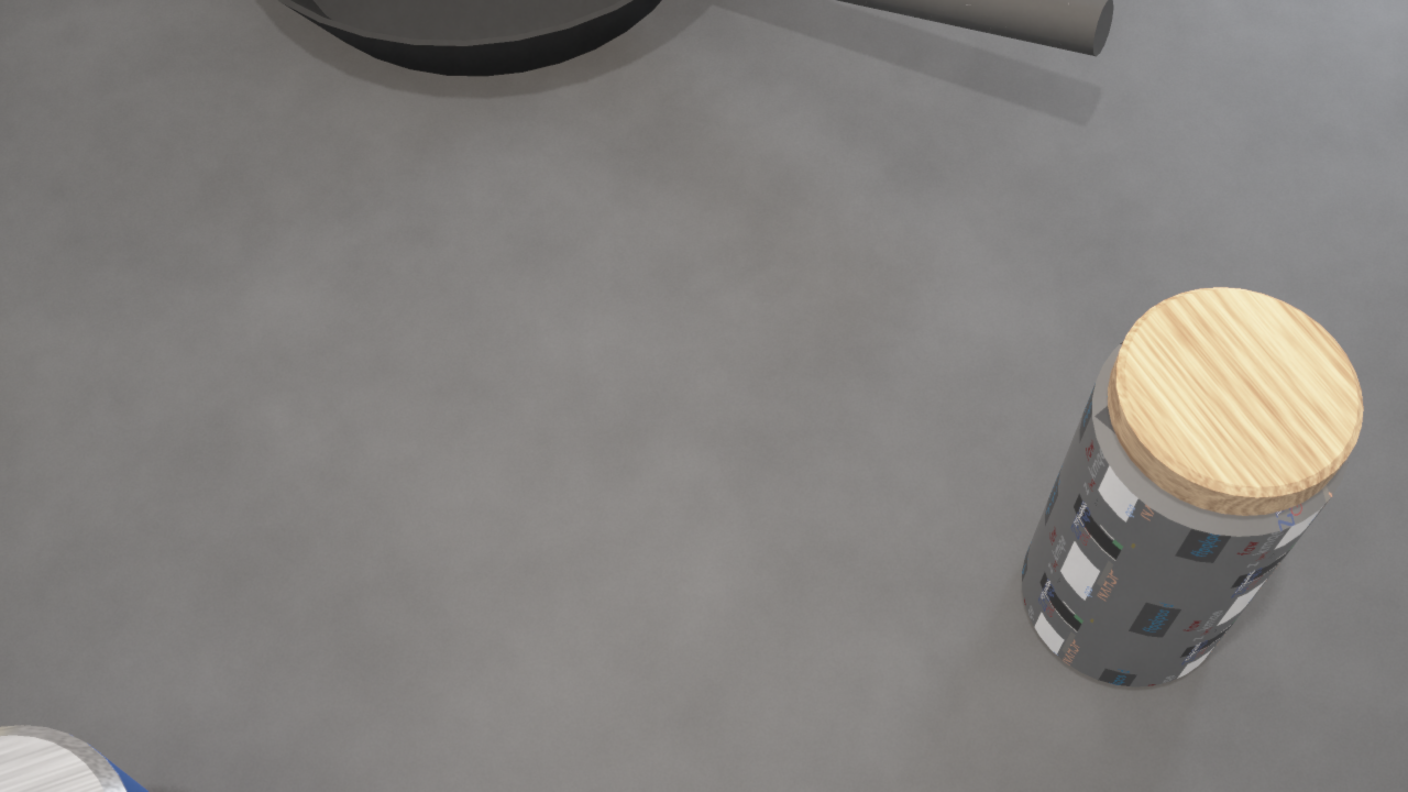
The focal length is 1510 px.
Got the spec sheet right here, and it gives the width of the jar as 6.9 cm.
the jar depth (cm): 38.9
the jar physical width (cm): 6.9
